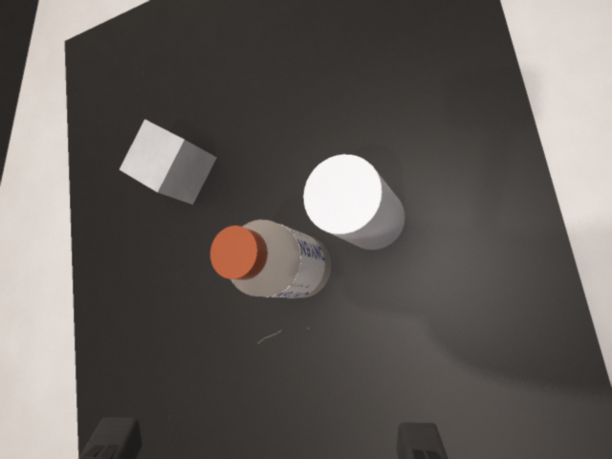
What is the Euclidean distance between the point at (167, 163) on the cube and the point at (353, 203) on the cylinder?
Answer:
Approximately 17 centimetres
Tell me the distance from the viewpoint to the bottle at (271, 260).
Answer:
Approximately 25.9 centimetres
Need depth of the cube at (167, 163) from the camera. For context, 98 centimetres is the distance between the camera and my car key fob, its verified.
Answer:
Approximately 34.9 centimetres
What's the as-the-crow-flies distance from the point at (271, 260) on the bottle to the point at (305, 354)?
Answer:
Approximately 10.7 centimetres
